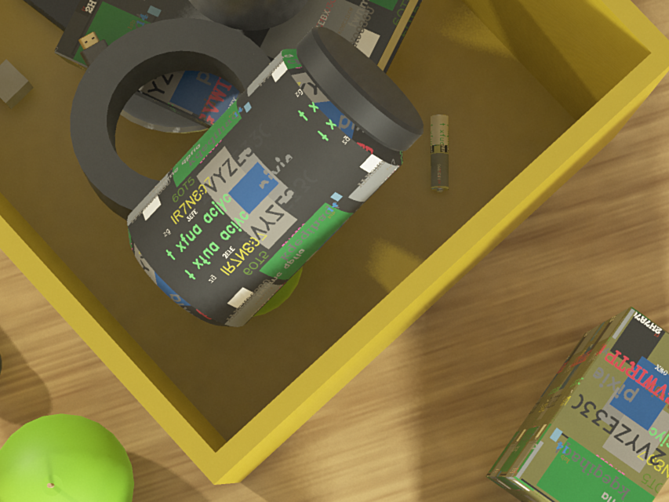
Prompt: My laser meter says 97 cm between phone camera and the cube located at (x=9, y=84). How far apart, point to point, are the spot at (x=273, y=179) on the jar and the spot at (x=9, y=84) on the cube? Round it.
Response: Around 25 cm

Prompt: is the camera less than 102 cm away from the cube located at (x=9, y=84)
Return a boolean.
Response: True

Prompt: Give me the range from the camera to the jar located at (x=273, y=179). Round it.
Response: Around 78 cm

